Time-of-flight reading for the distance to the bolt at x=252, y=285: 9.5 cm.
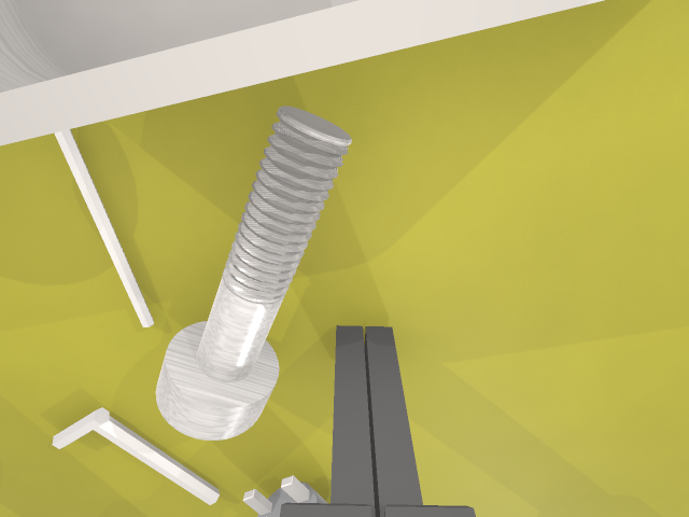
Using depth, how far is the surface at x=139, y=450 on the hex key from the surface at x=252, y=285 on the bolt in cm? 11.5 centimeters
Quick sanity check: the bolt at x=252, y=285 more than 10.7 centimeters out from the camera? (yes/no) No
